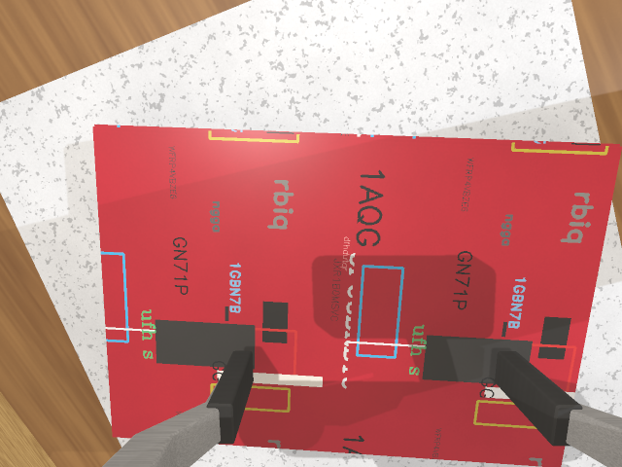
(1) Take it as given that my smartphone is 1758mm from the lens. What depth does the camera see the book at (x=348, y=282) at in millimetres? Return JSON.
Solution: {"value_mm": 121}
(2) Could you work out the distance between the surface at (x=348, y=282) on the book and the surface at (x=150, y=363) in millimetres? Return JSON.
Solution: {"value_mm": 91}
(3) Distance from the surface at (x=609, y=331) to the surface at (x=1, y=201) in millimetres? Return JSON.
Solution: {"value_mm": 291}
